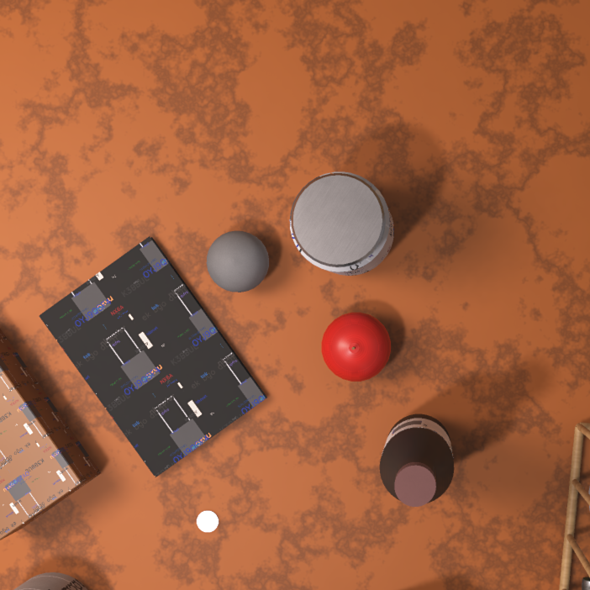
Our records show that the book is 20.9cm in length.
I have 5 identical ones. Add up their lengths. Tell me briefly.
Going by the figure you gave, it's 104.5cm.

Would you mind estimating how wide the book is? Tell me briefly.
14.5cm

